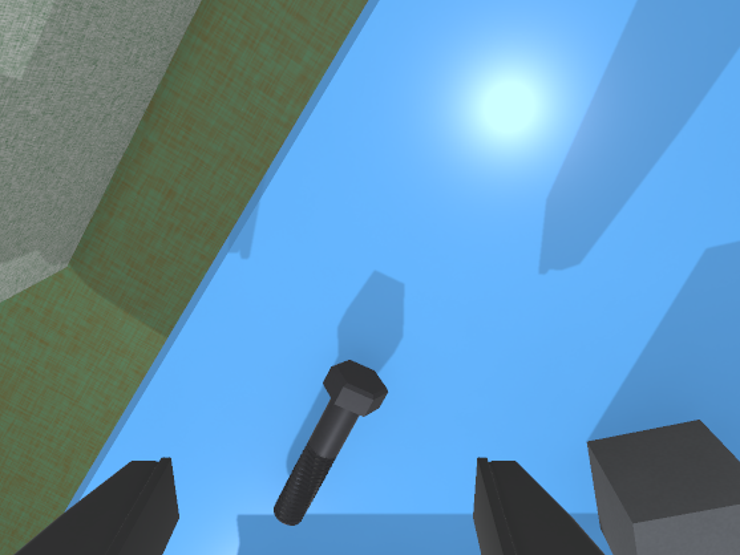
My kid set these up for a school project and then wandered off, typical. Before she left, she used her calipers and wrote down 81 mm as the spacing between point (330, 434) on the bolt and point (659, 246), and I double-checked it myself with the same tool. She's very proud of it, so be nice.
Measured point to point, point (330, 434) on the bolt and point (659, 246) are 81 mm apart.
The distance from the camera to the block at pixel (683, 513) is 104 mm.
